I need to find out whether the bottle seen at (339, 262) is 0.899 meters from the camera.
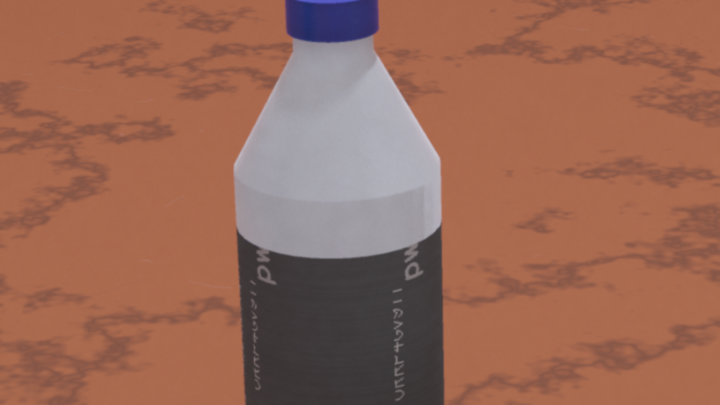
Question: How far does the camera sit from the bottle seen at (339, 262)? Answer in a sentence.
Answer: Its depth is about 0.729 meters.

